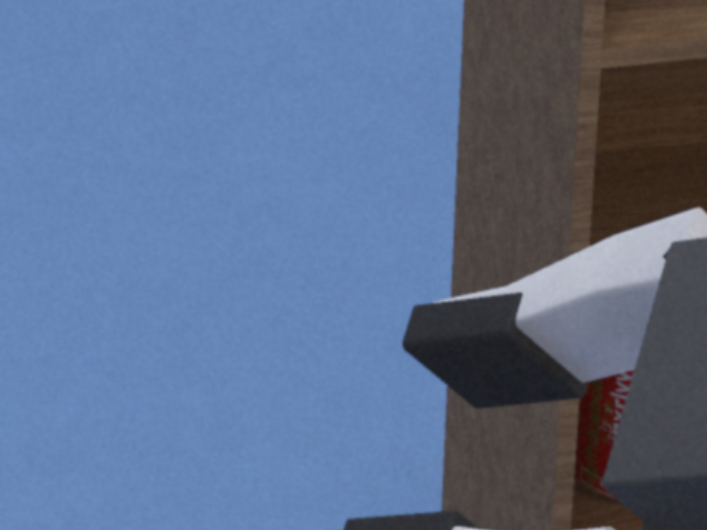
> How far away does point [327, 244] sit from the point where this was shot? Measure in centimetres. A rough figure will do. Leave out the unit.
288
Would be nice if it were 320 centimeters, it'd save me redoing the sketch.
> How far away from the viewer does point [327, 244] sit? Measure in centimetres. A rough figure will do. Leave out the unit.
288
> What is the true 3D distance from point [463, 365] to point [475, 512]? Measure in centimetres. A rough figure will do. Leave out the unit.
128
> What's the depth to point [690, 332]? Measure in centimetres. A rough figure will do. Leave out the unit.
68
